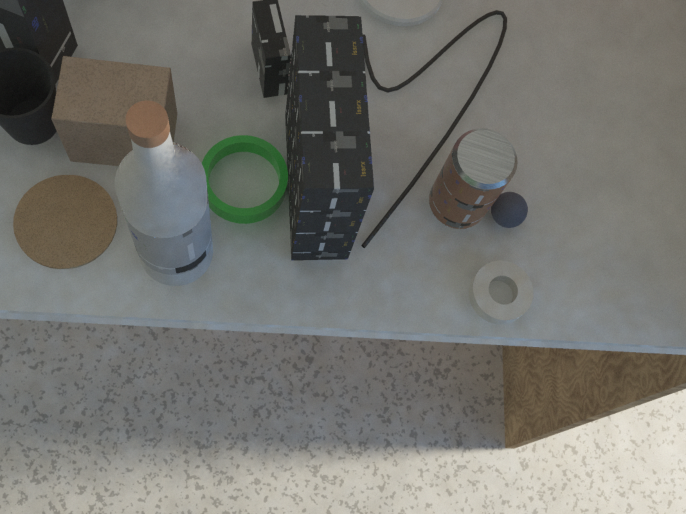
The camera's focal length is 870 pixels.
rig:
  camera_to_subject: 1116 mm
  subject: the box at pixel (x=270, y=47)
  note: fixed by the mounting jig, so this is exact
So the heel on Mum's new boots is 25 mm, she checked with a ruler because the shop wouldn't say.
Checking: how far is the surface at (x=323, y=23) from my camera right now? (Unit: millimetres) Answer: 976 mm
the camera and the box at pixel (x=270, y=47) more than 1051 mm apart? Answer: yep
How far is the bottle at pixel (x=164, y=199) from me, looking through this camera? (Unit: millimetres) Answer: 873 mm
